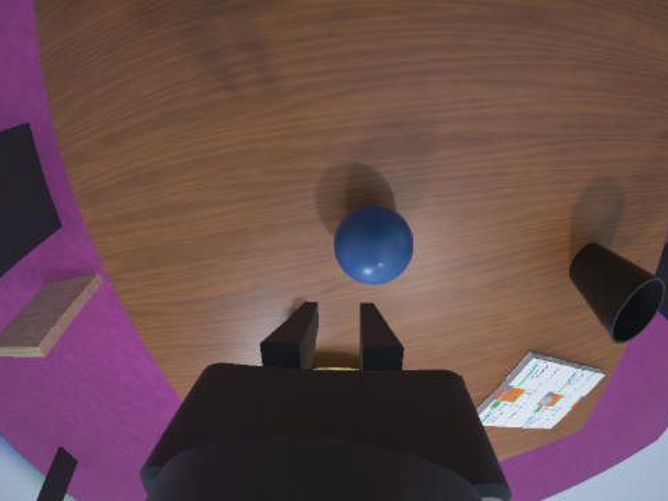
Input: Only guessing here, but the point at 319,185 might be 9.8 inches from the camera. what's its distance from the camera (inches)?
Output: 11.5 inches
